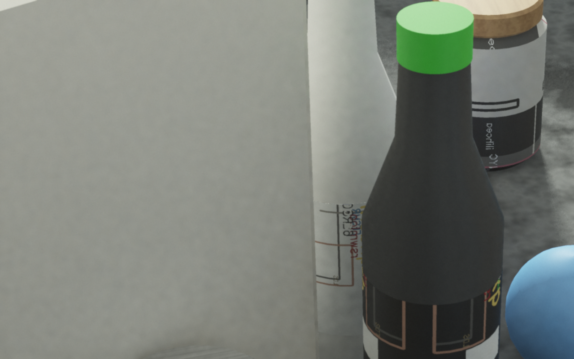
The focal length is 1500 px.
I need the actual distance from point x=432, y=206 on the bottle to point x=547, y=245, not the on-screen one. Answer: Going straight from point x=432, y=206 on the bottle to point x=547, y=245 covers 272 millimeters.
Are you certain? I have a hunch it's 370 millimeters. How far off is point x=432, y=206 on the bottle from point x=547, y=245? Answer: Point x=432, y=206 on the bottle and point x=547, y=245 are 272 millimeters apart.
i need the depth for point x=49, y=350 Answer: The camera is separated from point x=49, y=350 by 580 millimeters.
